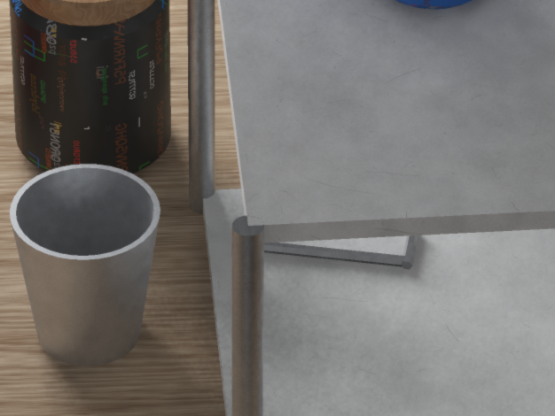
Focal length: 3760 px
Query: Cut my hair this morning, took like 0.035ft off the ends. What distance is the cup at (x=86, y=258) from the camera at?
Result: 6ft
